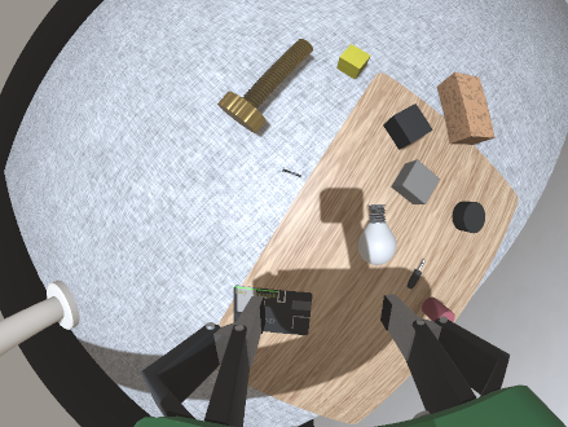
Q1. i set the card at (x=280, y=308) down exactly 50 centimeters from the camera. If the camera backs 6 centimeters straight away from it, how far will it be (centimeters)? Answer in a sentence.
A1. That comes to 56 centimeters.

